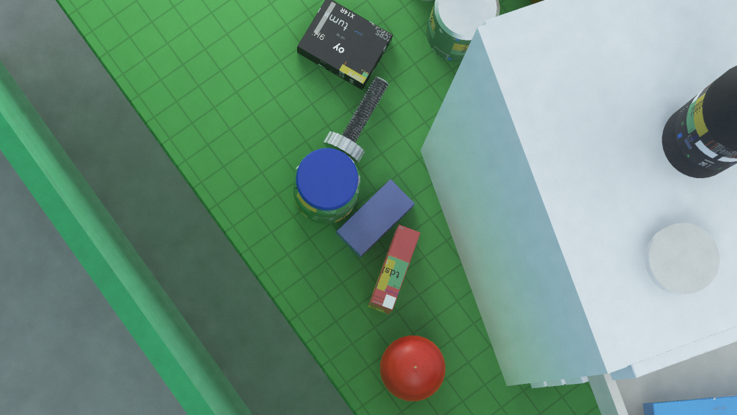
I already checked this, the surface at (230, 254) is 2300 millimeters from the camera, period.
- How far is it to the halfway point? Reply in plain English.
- That would be 1150 millimeters.
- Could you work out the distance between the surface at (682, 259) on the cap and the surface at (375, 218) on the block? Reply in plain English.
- Straight line: 582 millimeters.
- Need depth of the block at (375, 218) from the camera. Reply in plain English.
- It's 1639 millimeters away.
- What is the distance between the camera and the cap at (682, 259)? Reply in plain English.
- 1107 millimeters from the camera.
